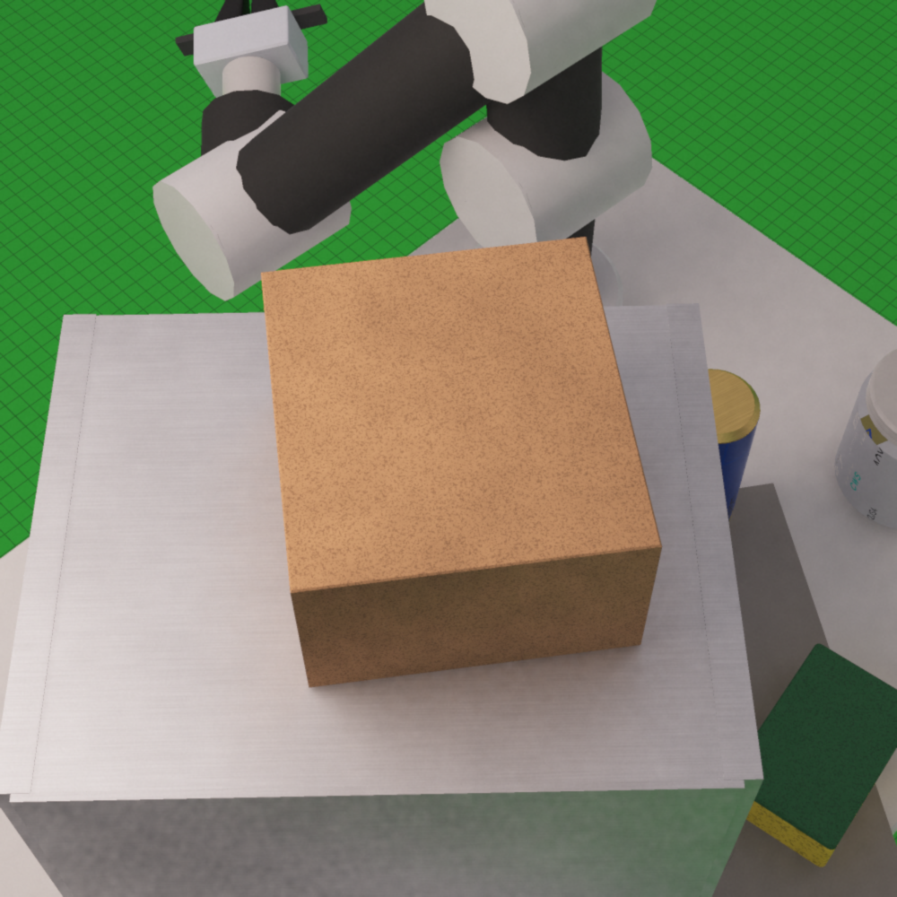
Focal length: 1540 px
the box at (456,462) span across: 147 millimeters
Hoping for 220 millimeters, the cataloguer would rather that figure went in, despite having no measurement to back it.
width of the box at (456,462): 147 millimeters
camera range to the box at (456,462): 633 millimeters
